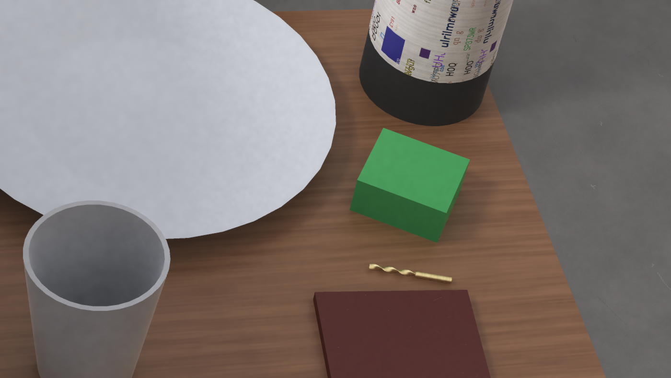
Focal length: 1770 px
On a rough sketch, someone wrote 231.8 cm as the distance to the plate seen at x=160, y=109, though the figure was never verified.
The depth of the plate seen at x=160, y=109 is 115.9 cm.
